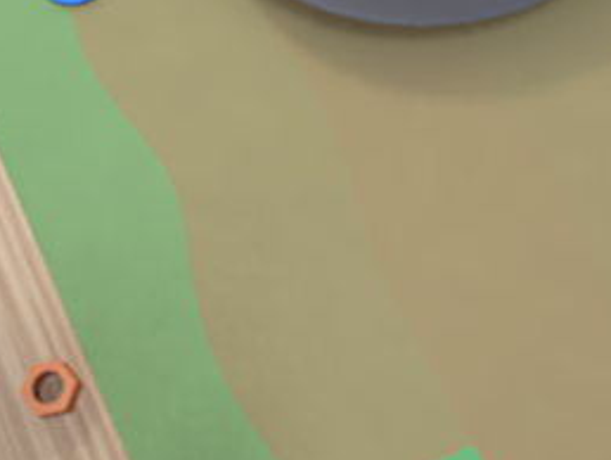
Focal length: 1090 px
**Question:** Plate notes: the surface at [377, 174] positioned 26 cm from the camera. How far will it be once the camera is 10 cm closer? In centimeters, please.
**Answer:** 16 cm

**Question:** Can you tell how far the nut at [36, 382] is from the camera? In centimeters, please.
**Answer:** 25.1 cm

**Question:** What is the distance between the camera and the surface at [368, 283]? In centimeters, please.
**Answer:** 25.3 cm

